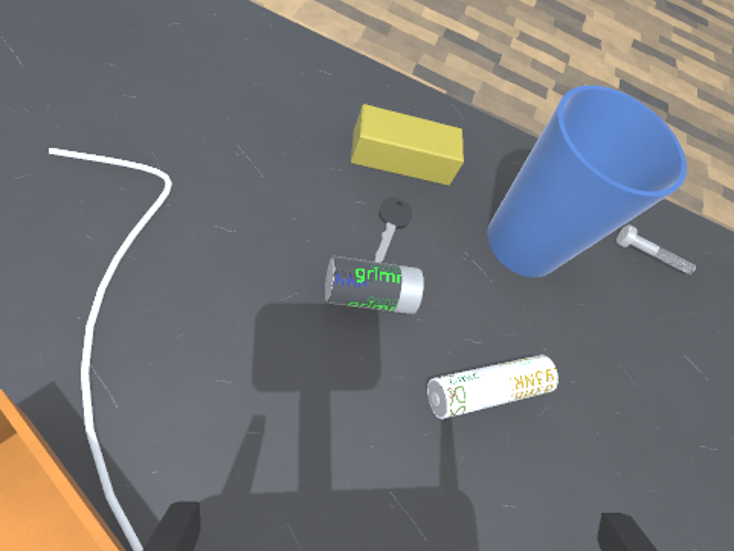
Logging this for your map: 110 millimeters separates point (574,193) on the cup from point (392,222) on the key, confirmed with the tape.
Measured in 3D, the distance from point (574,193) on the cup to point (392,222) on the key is 110 millimeters.
